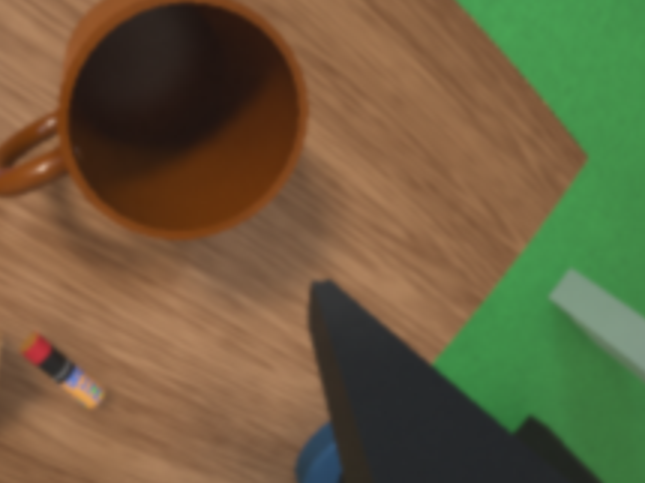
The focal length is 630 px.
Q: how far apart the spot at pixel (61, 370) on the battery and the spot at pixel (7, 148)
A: about 130 mm
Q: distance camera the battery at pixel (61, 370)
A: about 295 mm
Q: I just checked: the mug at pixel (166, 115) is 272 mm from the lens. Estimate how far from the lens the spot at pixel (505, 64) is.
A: about 334 mm
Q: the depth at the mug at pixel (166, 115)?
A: 272 mm
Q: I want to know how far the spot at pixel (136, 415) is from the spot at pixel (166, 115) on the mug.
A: about 173 mm
